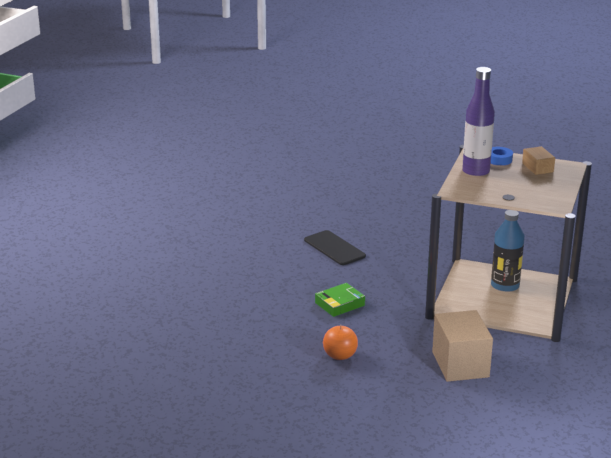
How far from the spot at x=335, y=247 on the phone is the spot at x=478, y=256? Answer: The segment joining the spot at x=335, y=247 on the phone and the spot at x=478, y=256 has a length of 0.34 m.
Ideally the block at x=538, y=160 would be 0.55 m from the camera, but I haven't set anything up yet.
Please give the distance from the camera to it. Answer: In camera coordinates, the block at x=538, y=160 has a depth of 2.6 m.
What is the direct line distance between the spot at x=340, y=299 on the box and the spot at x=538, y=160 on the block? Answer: Measured point to point, the spot at x=340, y=299 on the box and the spot at x=538, y=160 on the block are 0.53 m apart.
